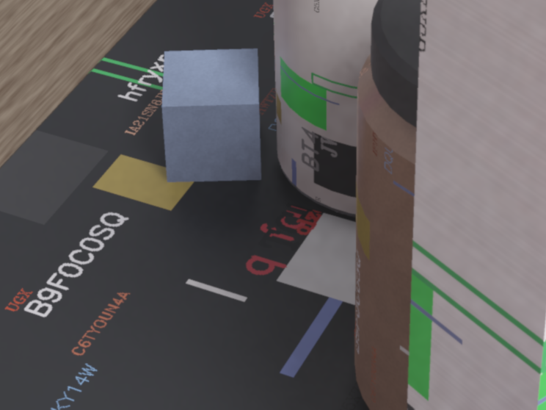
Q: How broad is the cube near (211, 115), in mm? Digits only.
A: 28
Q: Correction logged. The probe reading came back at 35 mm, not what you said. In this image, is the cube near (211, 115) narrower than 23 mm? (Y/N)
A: N
